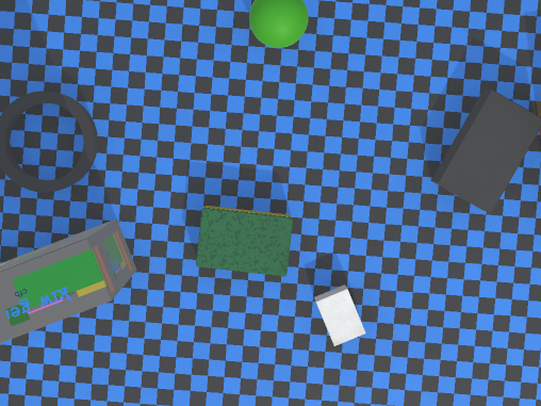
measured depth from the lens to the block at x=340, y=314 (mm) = 1097
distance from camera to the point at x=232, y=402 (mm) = 1131
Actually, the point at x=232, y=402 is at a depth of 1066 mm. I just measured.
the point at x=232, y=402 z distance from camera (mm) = 1066
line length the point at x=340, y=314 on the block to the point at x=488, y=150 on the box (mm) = 199
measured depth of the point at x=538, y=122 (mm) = 1015
